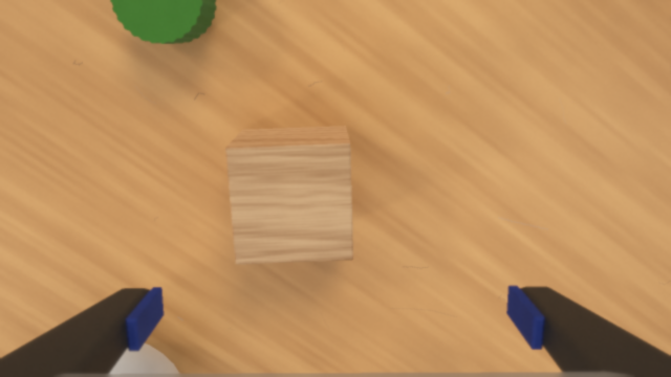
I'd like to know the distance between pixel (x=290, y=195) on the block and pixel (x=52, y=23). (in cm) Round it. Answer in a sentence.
That's roughly 9 cm.
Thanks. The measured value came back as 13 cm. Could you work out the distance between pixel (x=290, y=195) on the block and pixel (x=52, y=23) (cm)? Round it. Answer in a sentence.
I'll go with the given 13 cm.
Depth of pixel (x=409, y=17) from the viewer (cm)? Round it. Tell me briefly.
24 cm.
